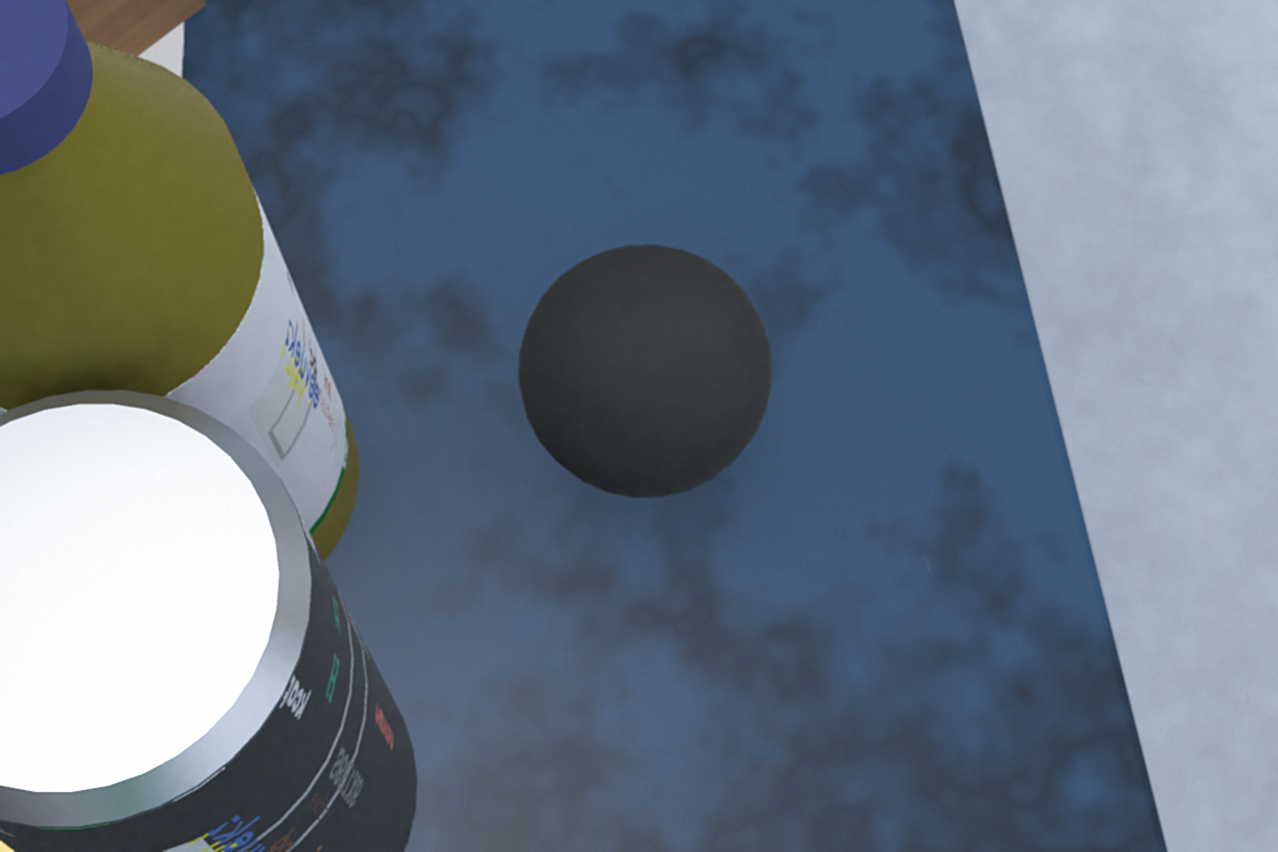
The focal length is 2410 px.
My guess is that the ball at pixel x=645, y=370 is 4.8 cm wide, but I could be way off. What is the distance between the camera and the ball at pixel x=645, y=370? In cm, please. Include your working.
True span ≈ 4.7 cm
Opposite edges: (518, 371), (771, 371)
Span in the image = 771 − 518 = 253 px
Depth = focal length × true span ÷ span in the image = 2410 × 4.7 ÷ 253 = 44.8 cm
